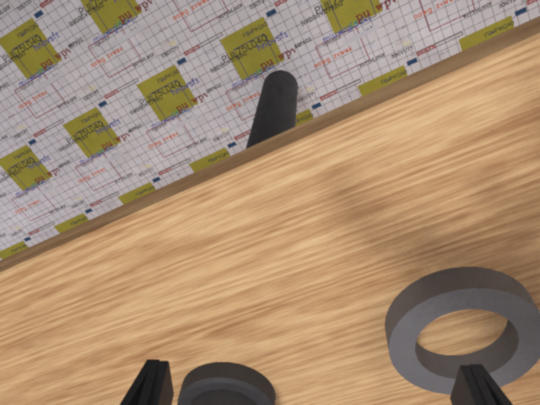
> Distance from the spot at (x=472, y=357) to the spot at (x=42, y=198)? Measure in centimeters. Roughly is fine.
137 centimeters
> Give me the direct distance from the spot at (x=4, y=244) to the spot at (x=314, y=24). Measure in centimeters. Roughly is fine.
120 centimeters
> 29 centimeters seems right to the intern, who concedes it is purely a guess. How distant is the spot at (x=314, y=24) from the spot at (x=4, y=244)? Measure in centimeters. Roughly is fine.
120 centimeters
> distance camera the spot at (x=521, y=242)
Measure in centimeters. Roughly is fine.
34 centimeters
